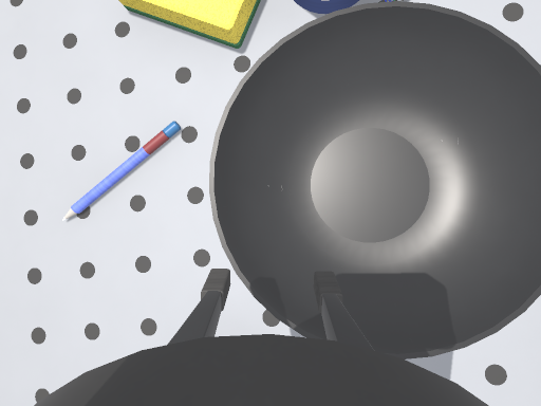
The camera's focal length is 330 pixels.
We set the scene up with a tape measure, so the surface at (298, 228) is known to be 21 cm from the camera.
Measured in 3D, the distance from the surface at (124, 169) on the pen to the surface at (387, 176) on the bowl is 18 cm.
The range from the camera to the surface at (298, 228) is 21 cm.
